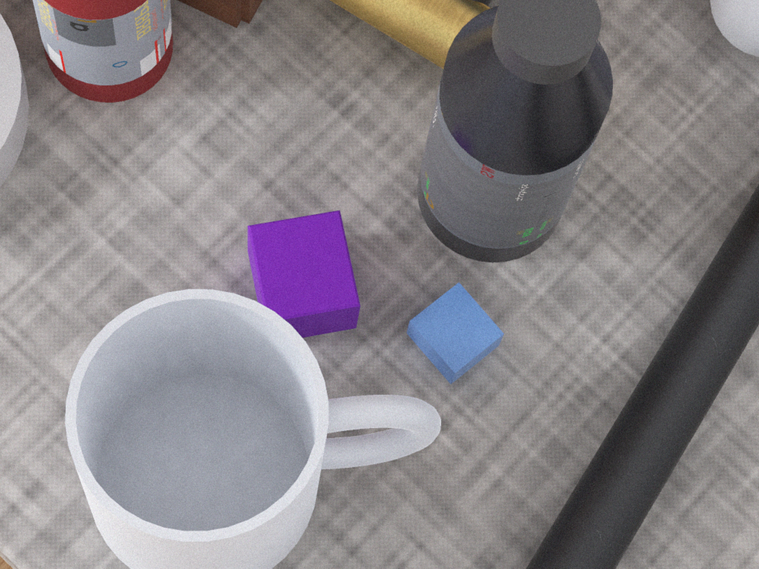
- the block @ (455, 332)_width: 2.4 cm.
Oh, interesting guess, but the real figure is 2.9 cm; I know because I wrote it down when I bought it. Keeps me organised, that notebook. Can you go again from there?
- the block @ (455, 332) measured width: 2.9 cm.
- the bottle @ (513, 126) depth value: 70.1 cm.
